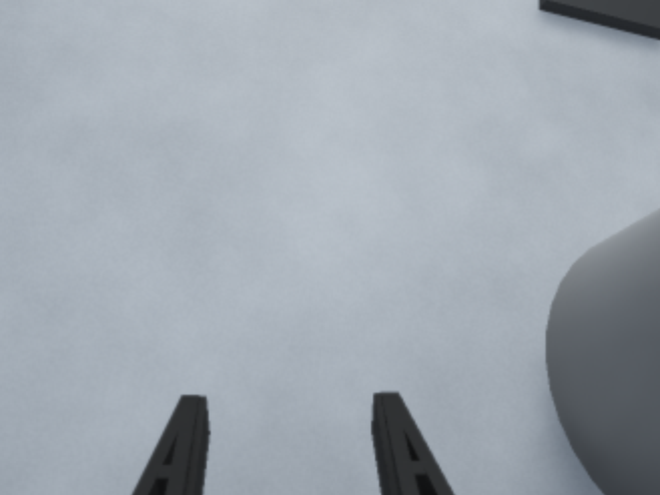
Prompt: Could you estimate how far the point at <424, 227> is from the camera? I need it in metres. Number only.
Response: 0.19

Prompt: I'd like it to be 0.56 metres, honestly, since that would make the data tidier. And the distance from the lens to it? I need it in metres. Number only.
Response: 0.19

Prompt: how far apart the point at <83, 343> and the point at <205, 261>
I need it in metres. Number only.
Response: 0.036

